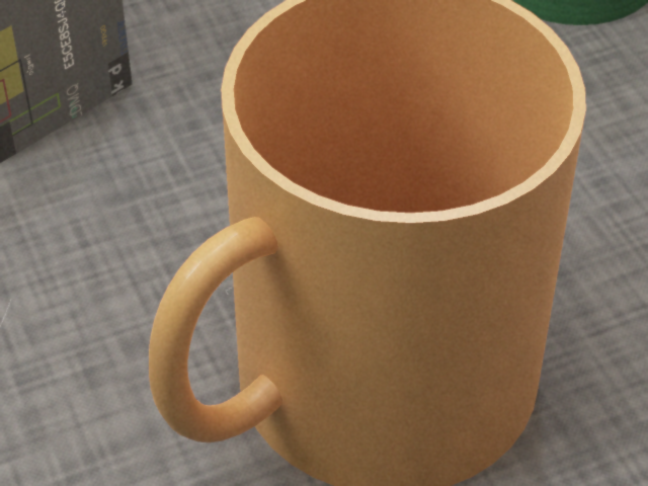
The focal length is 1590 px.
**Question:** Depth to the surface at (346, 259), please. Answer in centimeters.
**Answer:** 37.6 centimeters.

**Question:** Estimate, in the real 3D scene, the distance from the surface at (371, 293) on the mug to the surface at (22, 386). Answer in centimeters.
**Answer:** 13.9 centimeters.

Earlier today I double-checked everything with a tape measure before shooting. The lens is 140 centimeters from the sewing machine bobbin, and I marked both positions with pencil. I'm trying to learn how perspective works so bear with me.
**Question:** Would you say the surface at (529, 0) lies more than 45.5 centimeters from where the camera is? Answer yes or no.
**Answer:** Yes.

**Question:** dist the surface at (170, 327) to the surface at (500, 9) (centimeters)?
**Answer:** 12.2 centimeters.

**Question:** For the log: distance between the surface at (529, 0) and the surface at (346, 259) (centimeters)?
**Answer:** 23.7 centimeters.

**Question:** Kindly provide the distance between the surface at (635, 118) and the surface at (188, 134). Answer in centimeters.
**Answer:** 15.5 centimeters.

